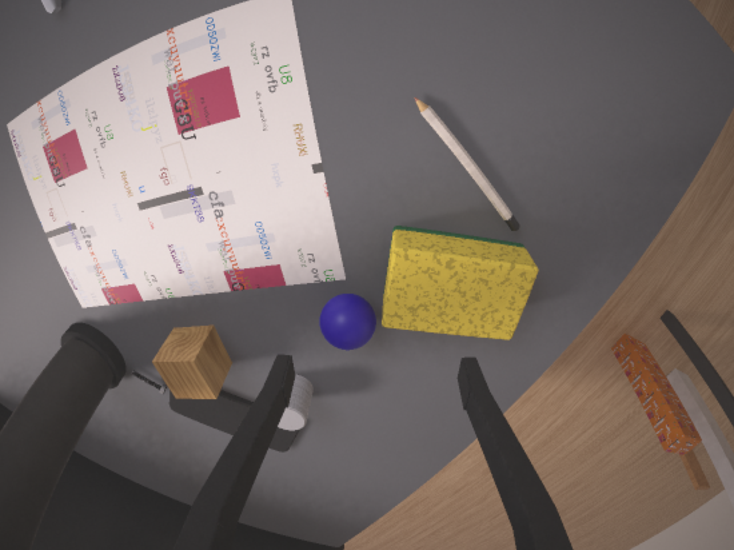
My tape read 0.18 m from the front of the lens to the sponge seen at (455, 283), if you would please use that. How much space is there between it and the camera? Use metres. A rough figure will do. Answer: 0.18
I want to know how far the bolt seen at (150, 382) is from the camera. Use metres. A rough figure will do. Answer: 0.28
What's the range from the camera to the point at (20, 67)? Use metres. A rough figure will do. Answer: 0.15
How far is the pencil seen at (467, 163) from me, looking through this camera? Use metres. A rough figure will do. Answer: 0.17
